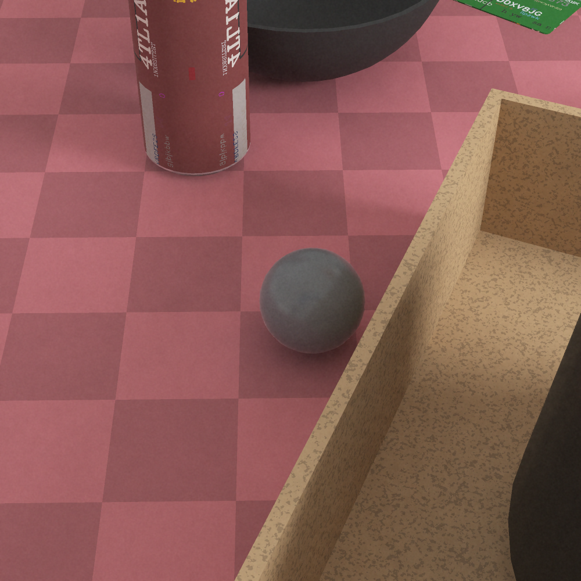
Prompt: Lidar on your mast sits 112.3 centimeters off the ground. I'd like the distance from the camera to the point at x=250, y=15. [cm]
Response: 63.8 cm

